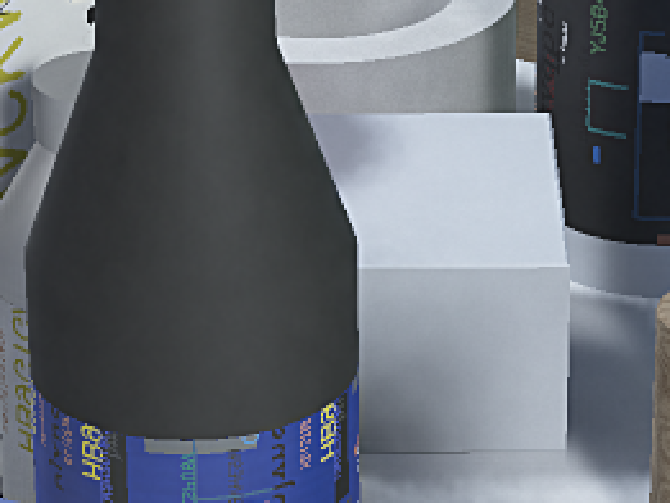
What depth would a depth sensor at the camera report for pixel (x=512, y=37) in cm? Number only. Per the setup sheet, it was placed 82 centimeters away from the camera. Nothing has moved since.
82
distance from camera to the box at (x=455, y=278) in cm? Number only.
69.3
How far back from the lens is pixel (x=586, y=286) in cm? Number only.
77.5
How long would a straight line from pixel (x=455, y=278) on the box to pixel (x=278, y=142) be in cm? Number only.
18.2
